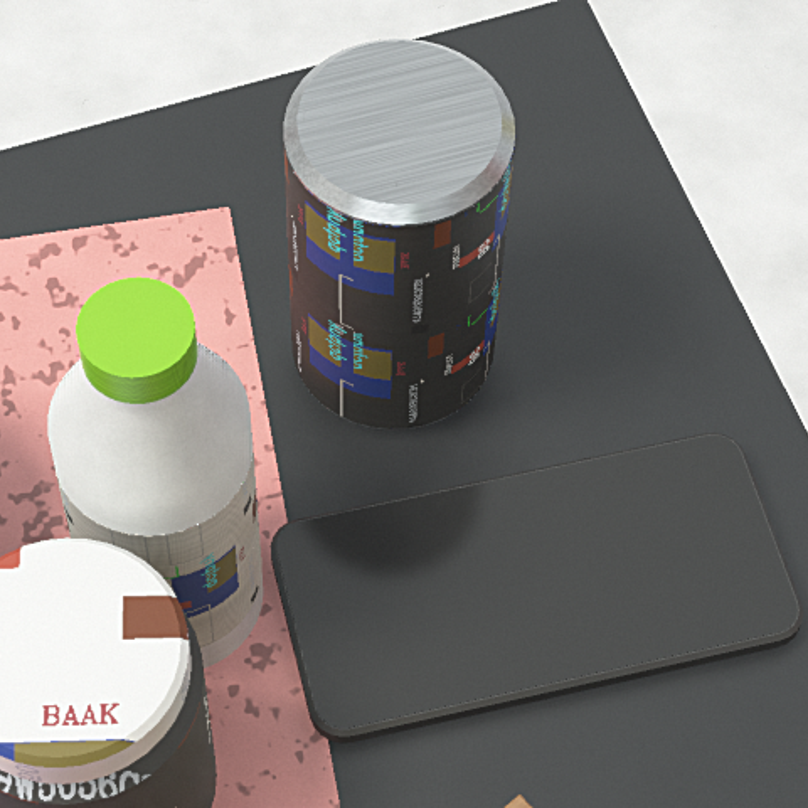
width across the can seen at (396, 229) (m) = 0.063
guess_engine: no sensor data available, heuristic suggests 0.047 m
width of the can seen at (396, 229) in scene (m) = 0.063
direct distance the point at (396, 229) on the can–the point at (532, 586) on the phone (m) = 0.129
